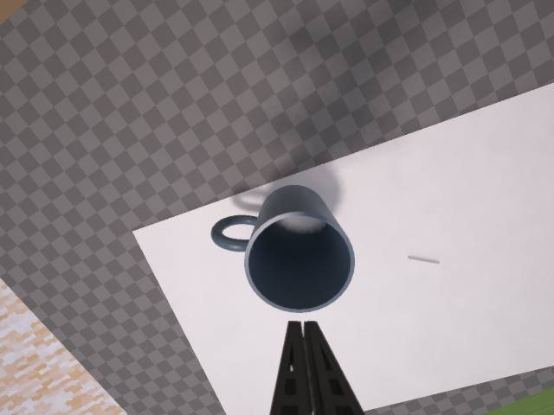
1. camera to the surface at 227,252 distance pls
Approximately 30.6 cm
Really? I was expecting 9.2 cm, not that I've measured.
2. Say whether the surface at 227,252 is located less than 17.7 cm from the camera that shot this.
Nope
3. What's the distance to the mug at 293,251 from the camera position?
Approximately 29.5 cm
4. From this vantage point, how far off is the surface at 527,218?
Approximately 28.6 cm
